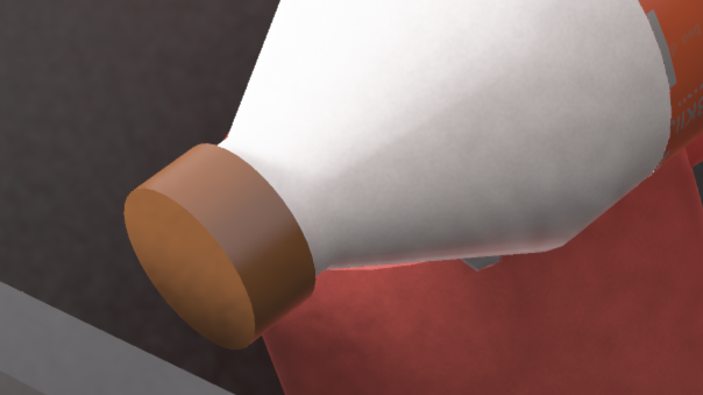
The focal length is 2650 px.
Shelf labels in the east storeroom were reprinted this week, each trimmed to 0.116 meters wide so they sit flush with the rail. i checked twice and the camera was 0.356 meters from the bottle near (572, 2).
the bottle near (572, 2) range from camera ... 0.356 meters
